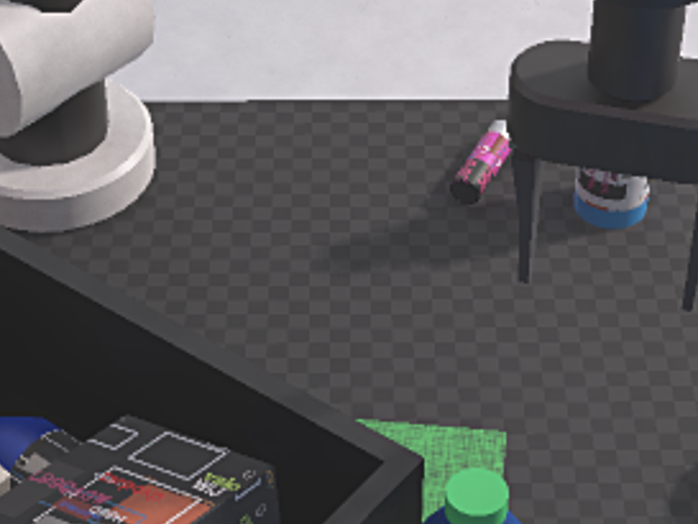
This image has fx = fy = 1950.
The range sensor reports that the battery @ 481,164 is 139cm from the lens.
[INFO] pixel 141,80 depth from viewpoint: 269cm.
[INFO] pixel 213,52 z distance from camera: 274cm.
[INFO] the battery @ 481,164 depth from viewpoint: 139cm.
